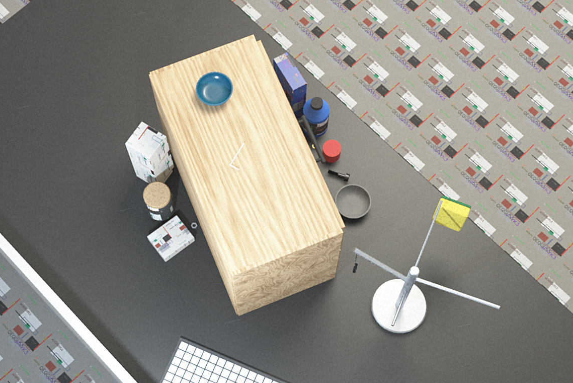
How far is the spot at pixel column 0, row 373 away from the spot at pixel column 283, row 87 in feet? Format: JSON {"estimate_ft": 4.2}
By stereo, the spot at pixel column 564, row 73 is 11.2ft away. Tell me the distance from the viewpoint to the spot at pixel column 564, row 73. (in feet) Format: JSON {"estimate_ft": 11.2}
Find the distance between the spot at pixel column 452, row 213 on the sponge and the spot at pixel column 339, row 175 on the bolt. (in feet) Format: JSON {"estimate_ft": 1.2}
